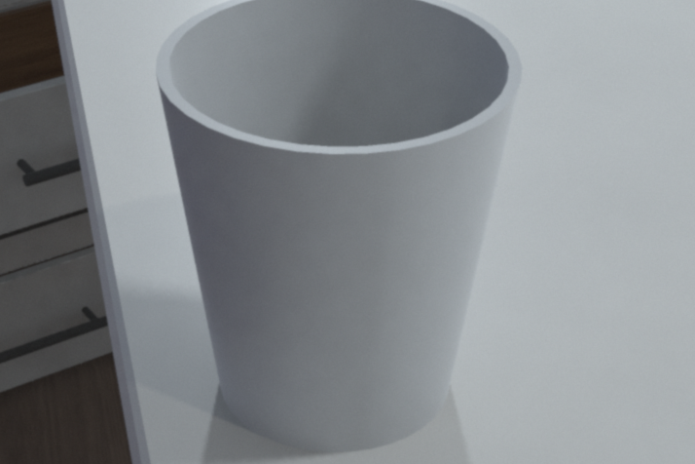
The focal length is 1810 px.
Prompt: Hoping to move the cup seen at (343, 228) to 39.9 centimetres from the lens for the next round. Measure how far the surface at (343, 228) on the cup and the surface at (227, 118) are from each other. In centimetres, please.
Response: I get 6.7 centimetres.

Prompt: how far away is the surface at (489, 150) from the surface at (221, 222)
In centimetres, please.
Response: Roughly 6.2 centimetres.

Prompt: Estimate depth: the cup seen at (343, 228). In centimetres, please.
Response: Roughly 39.2 centimetres.

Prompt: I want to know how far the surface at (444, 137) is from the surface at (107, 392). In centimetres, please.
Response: ~154.3 centimetres

